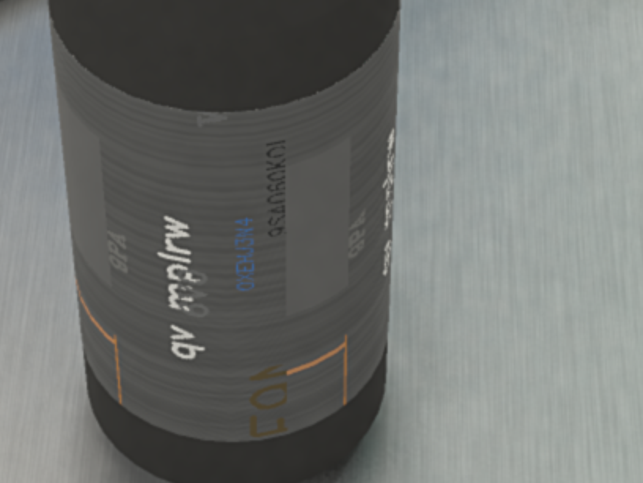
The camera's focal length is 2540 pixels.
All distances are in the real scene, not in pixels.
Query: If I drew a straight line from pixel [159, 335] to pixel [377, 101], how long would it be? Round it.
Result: They're about 6 cm apart.
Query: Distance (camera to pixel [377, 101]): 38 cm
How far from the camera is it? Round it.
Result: It's 38 cm, as stated.
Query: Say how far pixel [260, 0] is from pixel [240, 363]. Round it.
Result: Straight line: 8 cm.
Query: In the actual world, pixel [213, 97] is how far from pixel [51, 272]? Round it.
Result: 11 cm
